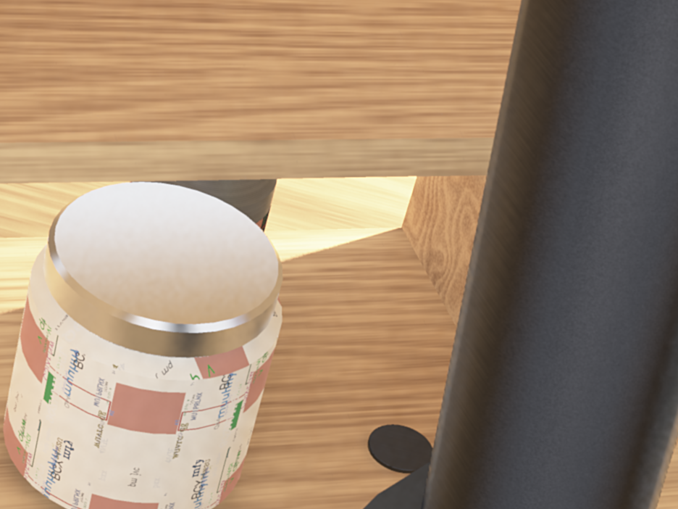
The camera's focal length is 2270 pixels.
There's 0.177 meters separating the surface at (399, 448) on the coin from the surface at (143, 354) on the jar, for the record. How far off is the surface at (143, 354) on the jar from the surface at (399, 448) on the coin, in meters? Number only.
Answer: 0.177
